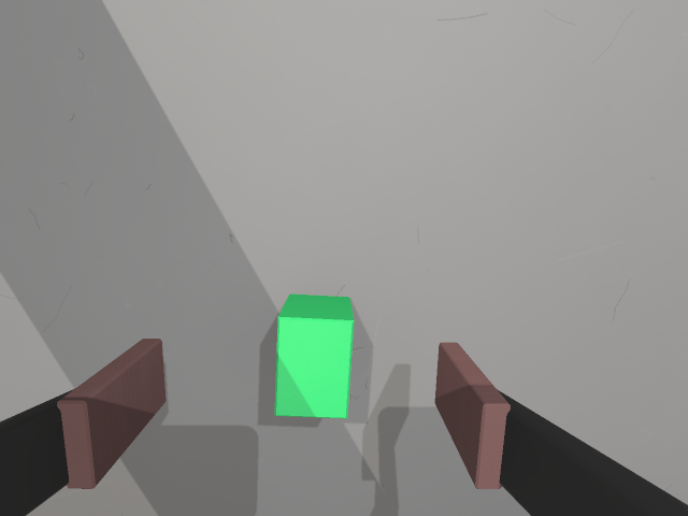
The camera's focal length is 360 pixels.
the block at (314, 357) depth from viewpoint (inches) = 4.6
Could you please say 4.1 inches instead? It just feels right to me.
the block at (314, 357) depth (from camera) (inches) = 4.6
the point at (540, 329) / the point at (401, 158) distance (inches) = 3.6
